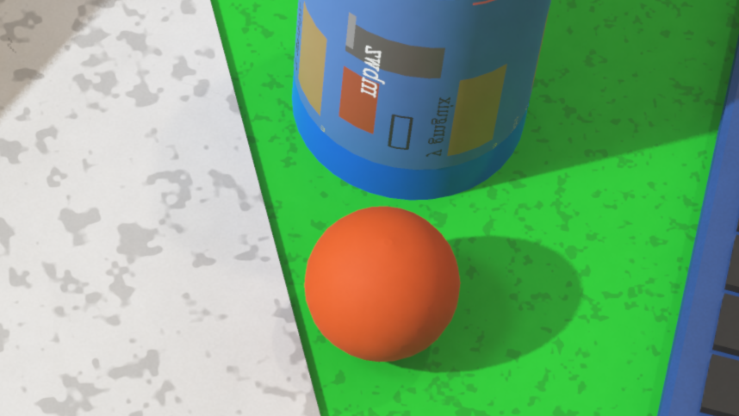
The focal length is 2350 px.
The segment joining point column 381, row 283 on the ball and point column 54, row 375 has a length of 89 mm.
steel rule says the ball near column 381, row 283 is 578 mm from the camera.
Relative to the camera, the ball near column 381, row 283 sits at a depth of 578 mm.
